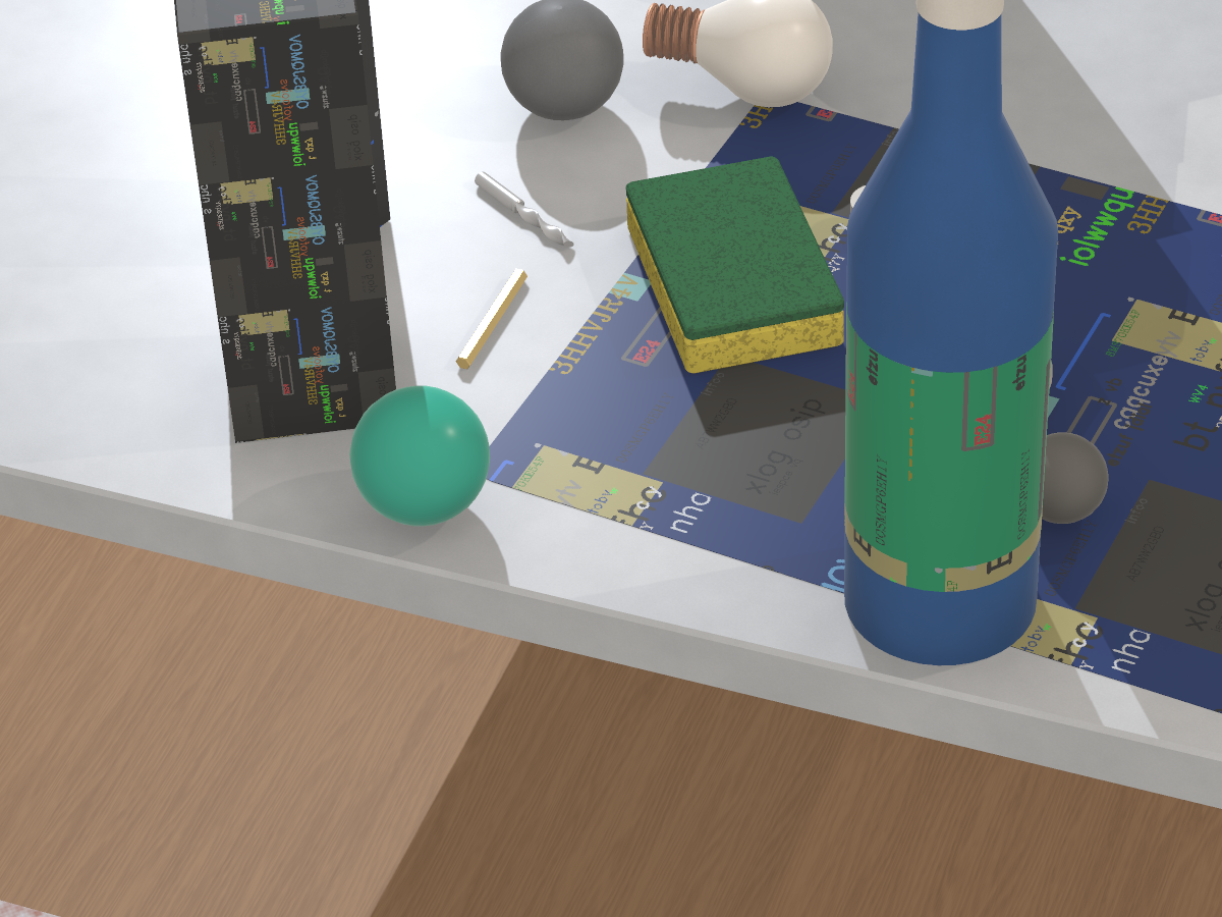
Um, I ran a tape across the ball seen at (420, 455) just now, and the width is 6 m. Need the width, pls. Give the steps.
6 m can't be right, so I'll go by the picture.
Distance from the camera ≈ 145.2 cm
Endpoints: (349, 456), (489, 456)
Size in the image = 489 - 349 = 140 px
Focal length ≈ 3620 px
True size = distance from the camera * size in the image / focal length = 145.2 * 140 / 3620 = 5.6 cm
